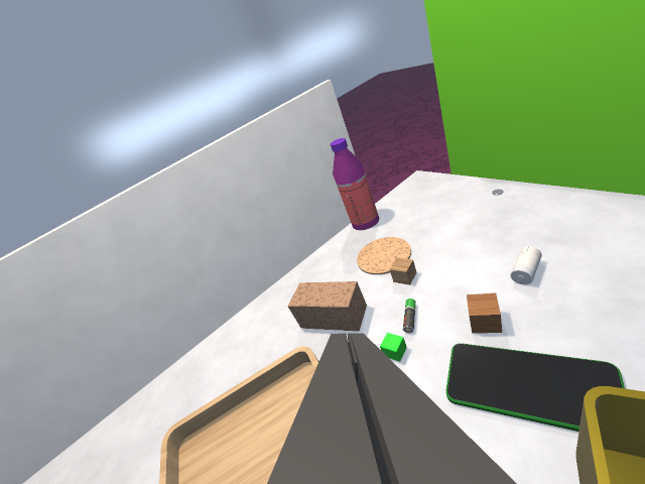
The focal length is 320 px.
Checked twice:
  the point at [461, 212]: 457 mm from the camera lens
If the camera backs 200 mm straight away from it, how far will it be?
657 mm.
